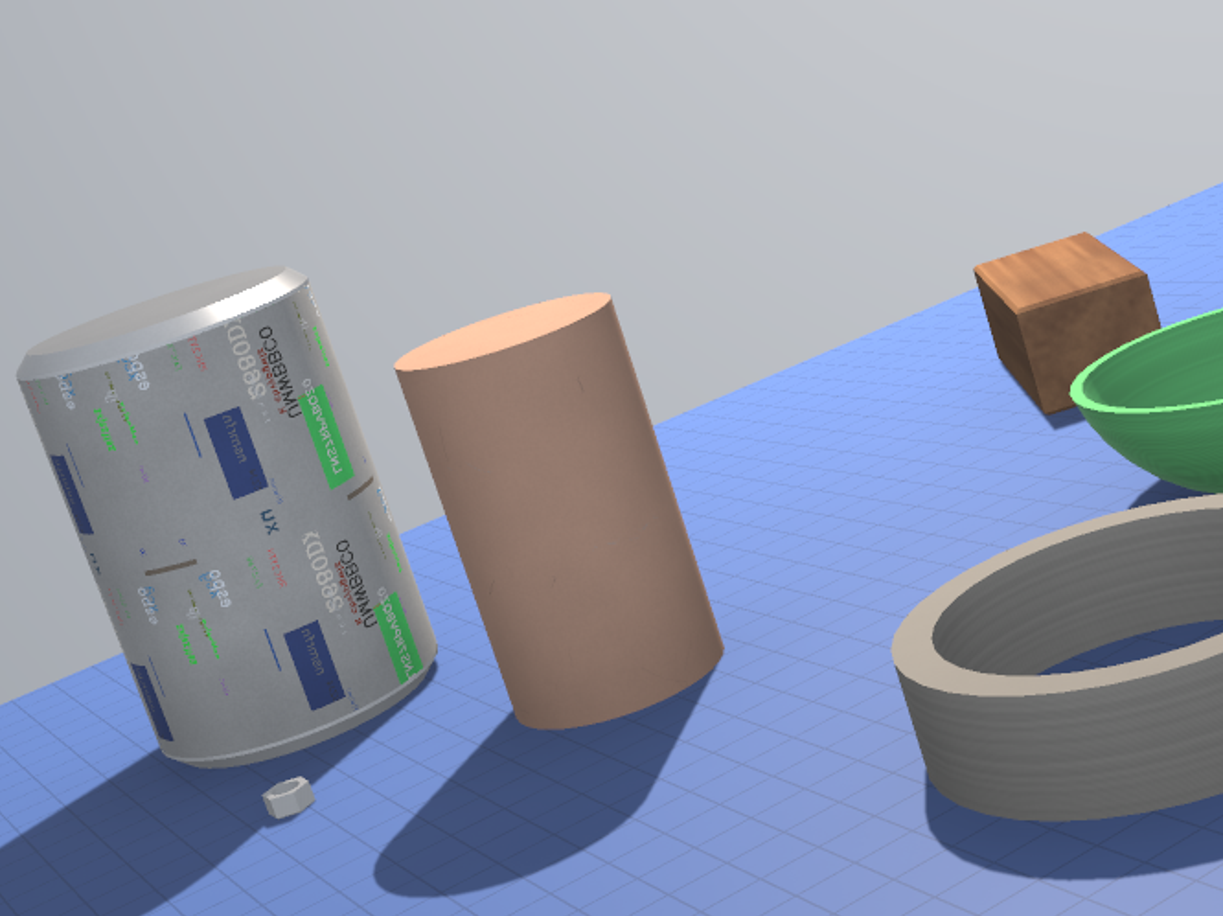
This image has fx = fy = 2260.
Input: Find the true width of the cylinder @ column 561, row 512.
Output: About 50 mm
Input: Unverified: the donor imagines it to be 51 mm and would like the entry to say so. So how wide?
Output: About 50 mm
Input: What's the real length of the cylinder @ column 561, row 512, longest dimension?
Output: About 96 mm
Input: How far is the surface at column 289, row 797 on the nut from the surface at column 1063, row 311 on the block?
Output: About 258 mm
